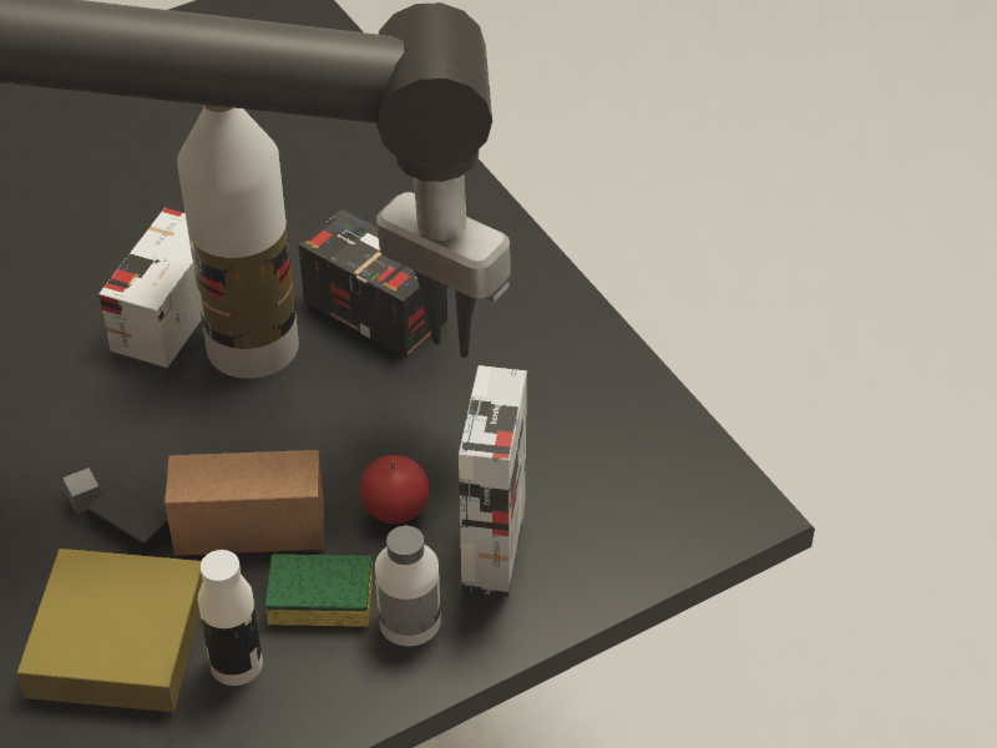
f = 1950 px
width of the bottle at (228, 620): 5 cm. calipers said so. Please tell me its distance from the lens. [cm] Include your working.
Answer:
Real size ≈ 5.0 cm, as given
Endpoints: (202, 622), (254, 613)
Size in the image = √((254 - 202)² + (622 - 613)²) = 53 px
Depth = focal length · real size / size in the image = 1950 · 5.0 / 53 = 184.0 cm
